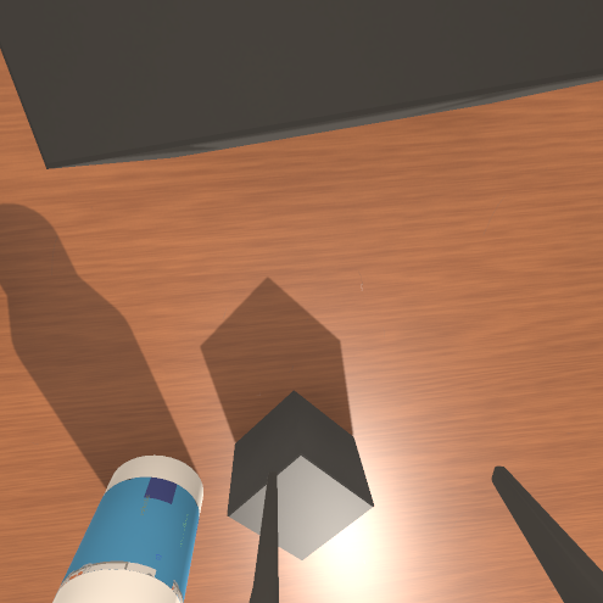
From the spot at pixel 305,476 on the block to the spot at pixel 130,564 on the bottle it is 8 cm.
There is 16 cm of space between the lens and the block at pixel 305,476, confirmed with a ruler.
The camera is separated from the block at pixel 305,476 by 16 cm.
